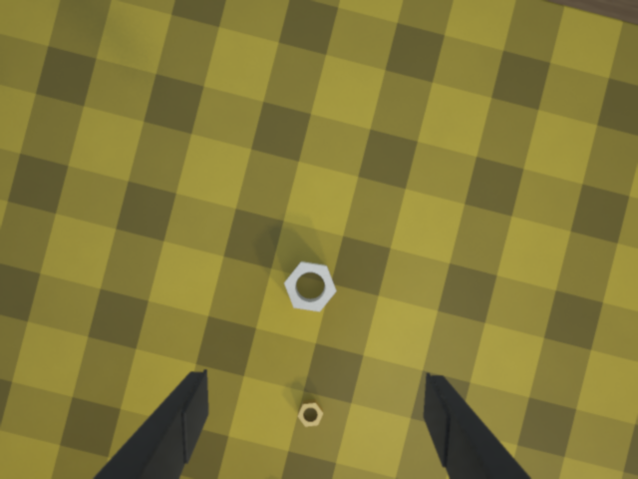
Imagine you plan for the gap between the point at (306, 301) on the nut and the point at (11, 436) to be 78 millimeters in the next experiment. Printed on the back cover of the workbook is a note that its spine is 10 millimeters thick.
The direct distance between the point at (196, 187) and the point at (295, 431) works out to 117 millimeters.
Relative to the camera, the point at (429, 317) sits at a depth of 197 millimeters.
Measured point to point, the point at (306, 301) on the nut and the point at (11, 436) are 144 millimeters apart.
